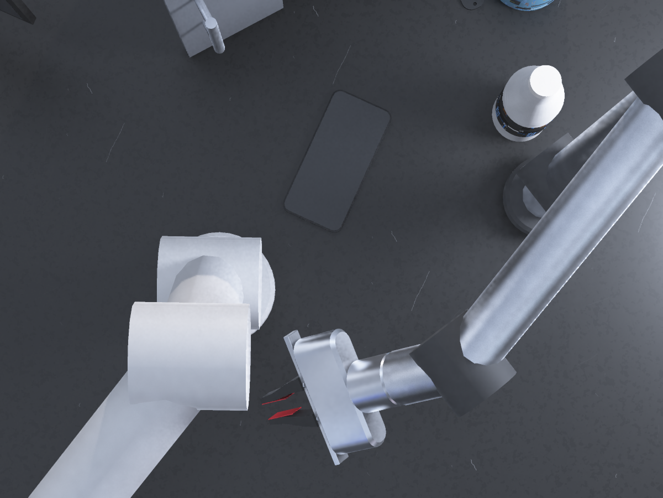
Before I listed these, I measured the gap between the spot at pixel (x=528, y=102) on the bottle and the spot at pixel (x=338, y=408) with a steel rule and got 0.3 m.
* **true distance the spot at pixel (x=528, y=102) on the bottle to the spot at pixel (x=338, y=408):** 0.3 m
